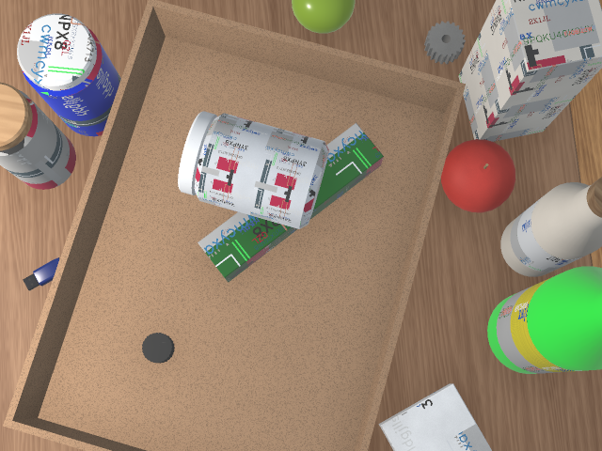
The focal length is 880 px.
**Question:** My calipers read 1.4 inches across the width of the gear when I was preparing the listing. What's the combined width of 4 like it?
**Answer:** That would be 5.6 inches.

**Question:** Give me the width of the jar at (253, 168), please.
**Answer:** 3 inches wide.

